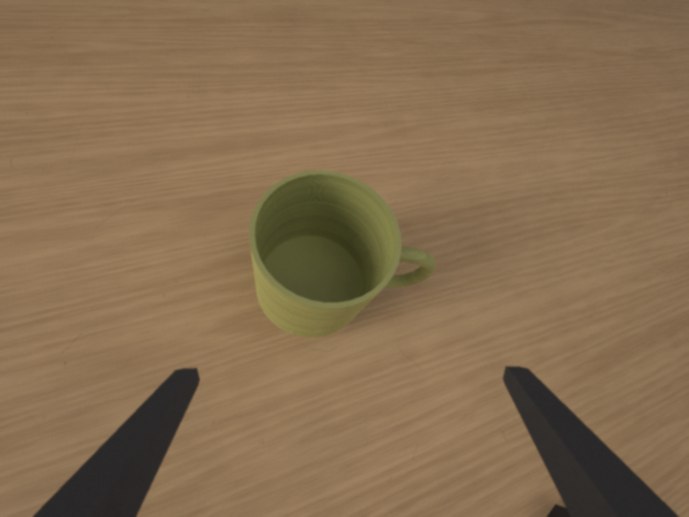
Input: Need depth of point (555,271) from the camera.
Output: Depth: 31.9cm.
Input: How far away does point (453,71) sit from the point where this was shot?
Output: Around 40.8cm.
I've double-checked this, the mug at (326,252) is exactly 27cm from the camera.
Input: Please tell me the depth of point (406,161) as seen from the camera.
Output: 33.1cm.
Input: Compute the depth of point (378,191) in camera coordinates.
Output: It's 31cm away.
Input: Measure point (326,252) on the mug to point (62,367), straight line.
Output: It comes to 18.8cm.
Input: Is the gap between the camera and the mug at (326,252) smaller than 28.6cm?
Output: Yes
